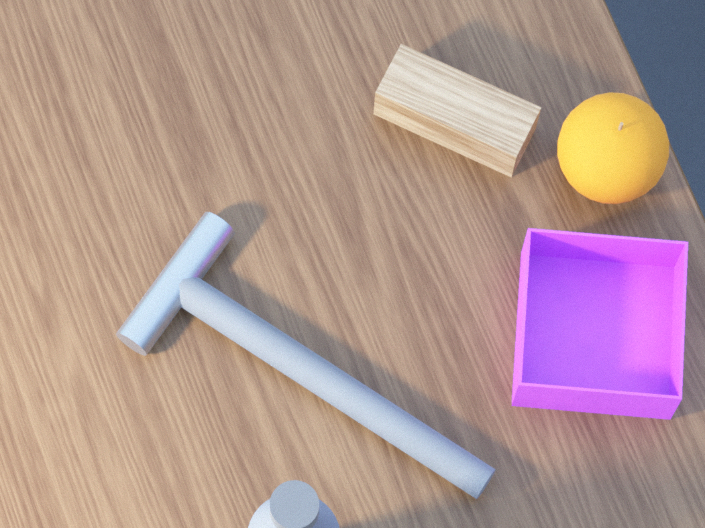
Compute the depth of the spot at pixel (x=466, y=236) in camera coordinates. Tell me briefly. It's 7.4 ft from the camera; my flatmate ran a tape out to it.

Along the camera's viewing axis, the spot at pixel (x=466, y=236) is 7.4 ft out.

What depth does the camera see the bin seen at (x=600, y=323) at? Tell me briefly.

Seen from the camera, the bin seen at (x=600, y=323) lies at a depth of 7.3 ft.

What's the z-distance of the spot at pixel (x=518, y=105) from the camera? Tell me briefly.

The spot at pixel (x=518, y=105) is at a depth of 7.4 ft.

